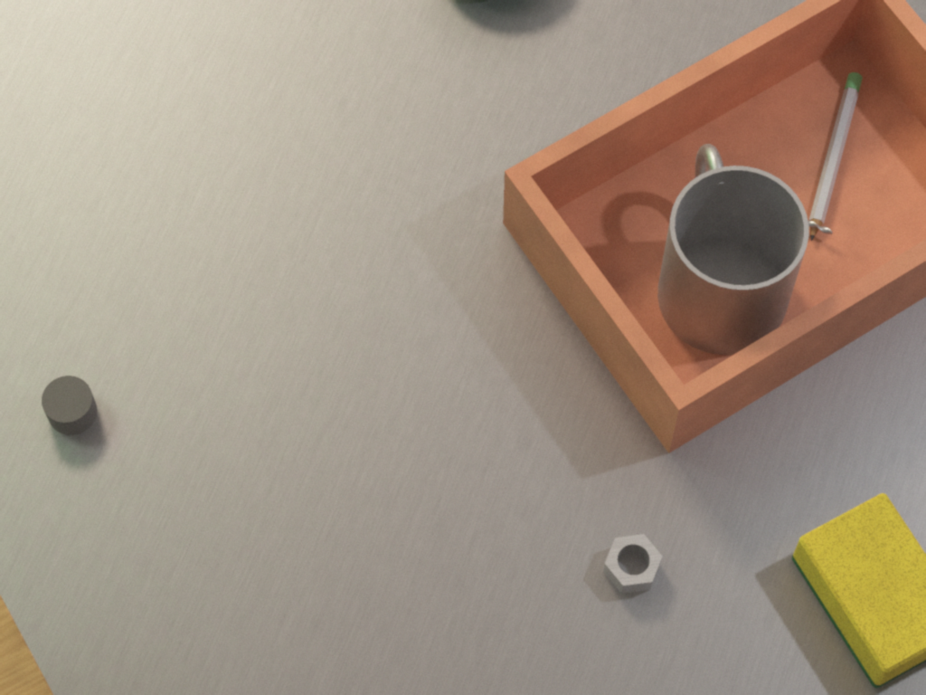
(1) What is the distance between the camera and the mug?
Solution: 150 cm, roughly.
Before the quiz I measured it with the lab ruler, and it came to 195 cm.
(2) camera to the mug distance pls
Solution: No need to estimate: it's 195 cm.
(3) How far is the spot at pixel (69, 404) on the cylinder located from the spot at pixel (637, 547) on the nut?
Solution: I get 49 cm.
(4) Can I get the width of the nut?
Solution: 4 cm wide.
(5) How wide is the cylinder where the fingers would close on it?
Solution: 4 cm wide.
